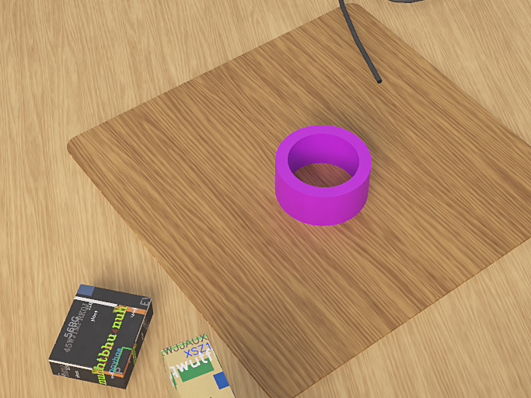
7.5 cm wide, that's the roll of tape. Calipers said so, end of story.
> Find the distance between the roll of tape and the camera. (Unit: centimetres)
87.2
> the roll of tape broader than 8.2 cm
no
